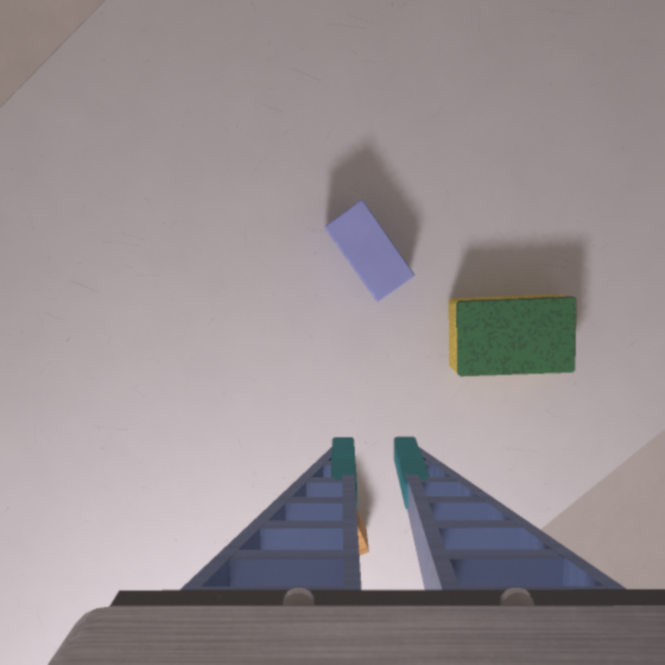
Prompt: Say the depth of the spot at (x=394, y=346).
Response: 48 cm or so.

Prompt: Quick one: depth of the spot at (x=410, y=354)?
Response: It's about 48.1 cm away.

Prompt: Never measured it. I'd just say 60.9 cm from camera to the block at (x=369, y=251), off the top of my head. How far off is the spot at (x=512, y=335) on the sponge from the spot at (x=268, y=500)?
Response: Straight line: 26.4 cm.

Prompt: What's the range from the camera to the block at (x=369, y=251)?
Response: The camera is 43.2 cm from the block at (x=369, y=251).

